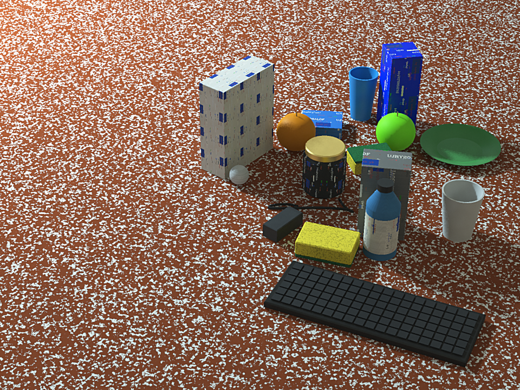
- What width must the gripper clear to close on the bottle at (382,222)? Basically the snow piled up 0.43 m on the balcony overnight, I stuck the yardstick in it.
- About 0.06 m.
